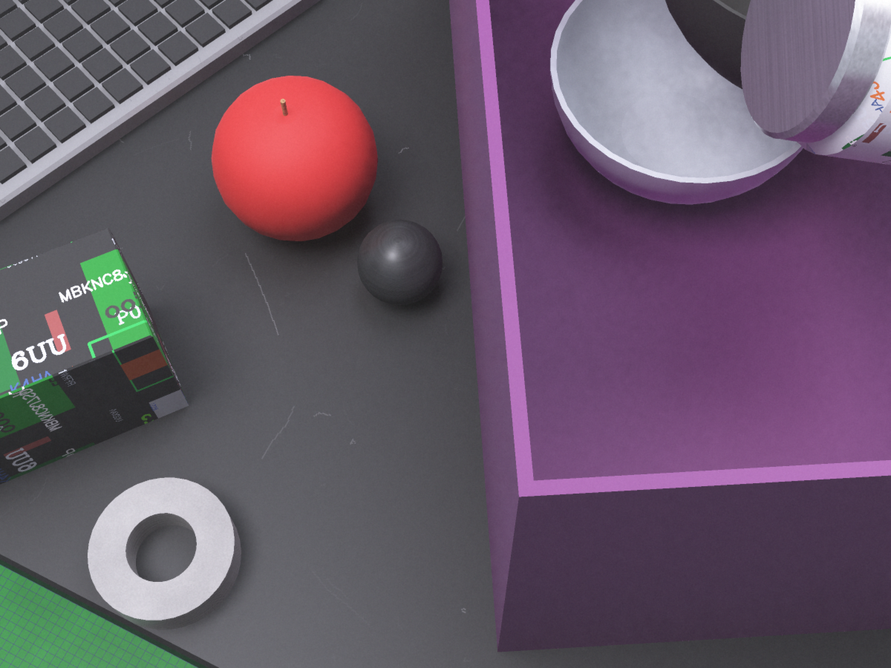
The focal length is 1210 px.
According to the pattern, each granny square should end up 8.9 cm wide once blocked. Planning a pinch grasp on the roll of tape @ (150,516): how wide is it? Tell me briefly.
Approximately 6.5 cm.
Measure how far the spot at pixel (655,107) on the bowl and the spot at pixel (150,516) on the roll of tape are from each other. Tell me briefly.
My estimate is 34.3 cm.
